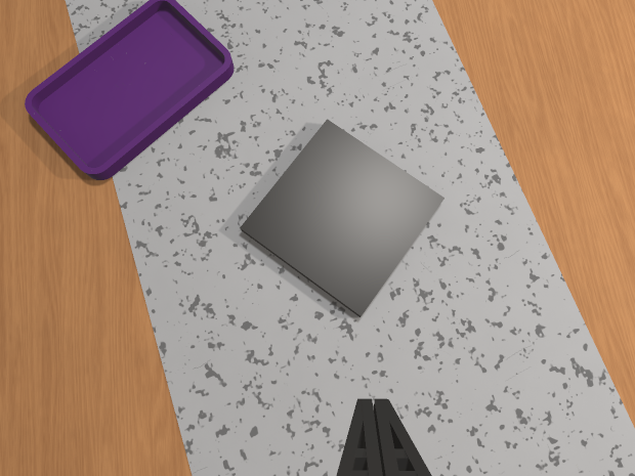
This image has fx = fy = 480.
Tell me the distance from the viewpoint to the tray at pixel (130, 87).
38.4 cm

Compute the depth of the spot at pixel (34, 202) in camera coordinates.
36.5 cm

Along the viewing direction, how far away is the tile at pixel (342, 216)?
35.2 cm

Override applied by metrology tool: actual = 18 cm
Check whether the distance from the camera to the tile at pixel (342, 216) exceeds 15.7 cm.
Yes

